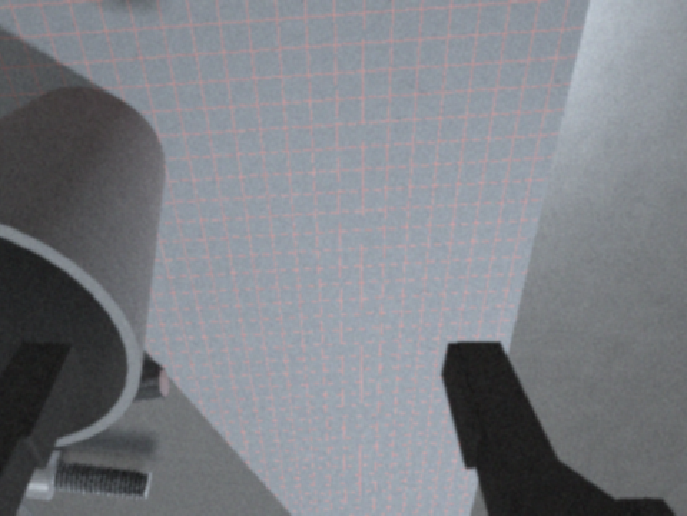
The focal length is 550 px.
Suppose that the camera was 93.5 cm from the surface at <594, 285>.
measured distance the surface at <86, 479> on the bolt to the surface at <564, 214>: 77.3 cm.
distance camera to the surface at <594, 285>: 93.5 cm.
